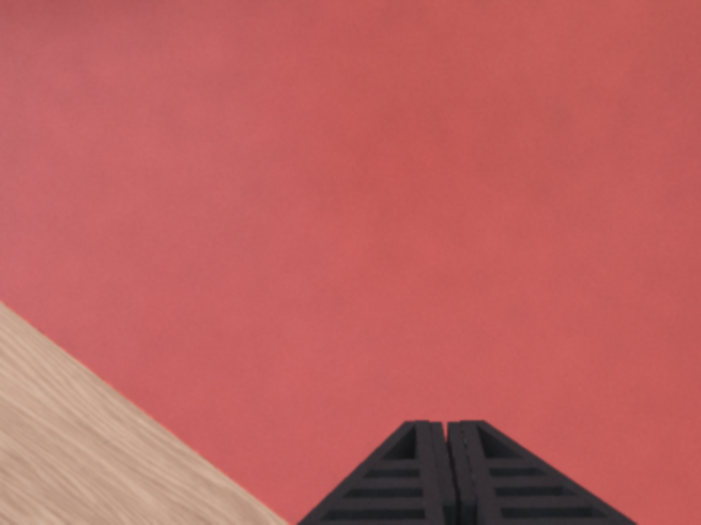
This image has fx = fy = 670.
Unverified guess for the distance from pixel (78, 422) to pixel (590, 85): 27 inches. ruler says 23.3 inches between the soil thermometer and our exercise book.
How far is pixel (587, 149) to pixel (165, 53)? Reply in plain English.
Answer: 4.4 inches
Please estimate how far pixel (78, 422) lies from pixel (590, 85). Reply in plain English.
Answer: That's roughly 33.9 inches.
